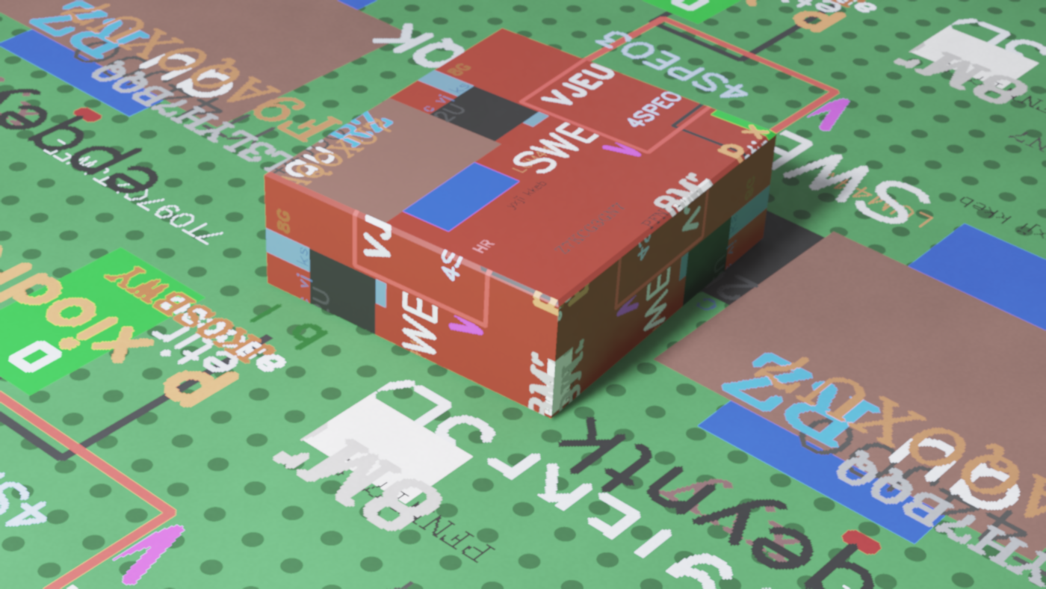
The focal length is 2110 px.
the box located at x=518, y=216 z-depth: 41.9 cm
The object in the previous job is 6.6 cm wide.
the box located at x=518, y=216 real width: 8.2 cm
